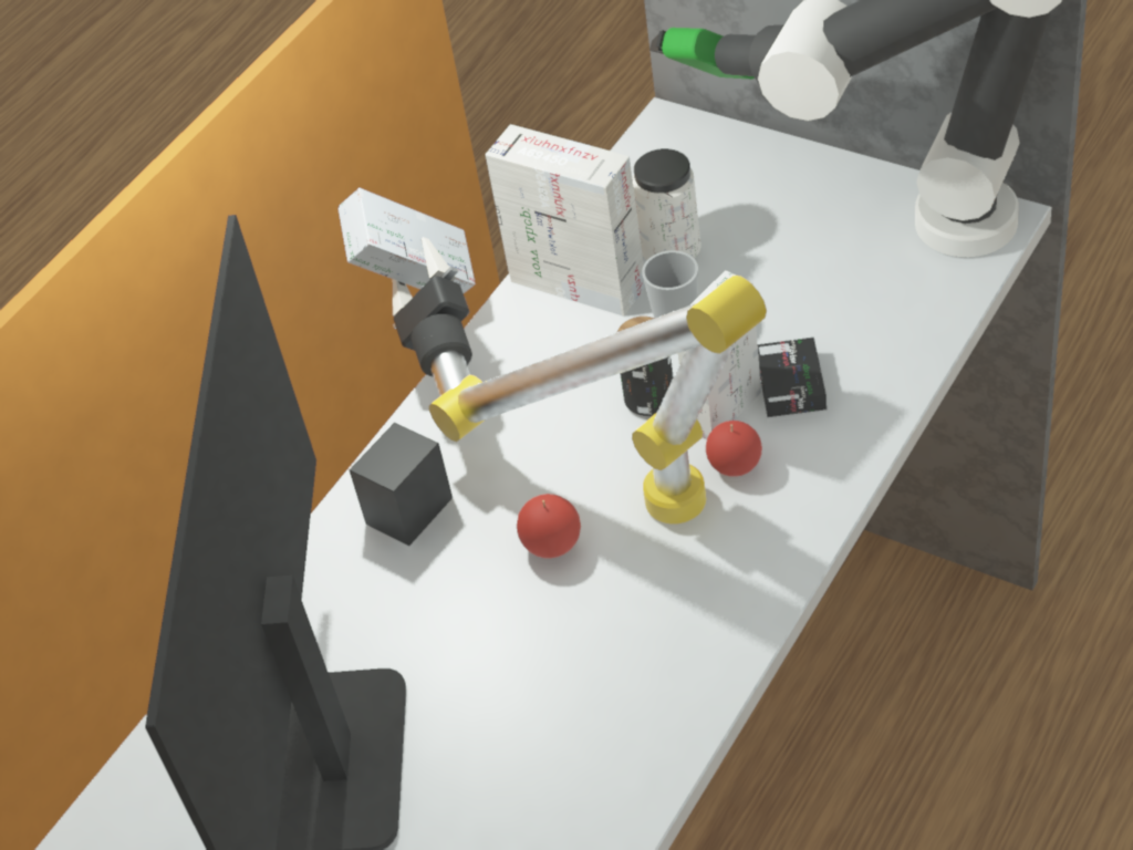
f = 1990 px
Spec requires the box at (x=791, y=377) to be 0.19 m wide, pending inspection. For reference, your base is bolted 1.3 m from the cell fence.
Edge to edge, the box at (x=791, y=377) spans 0.07 m.
